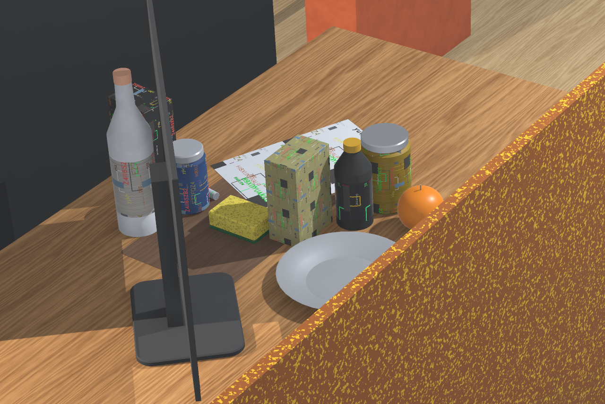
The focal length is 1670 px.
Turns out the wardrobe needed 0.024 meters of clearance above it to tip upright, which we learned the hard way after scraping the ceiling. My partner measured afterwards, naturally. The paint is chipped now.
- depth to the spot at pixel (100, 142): 3.26 meters
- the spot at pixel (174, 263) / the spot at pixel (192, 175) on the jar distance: 0.34 meters
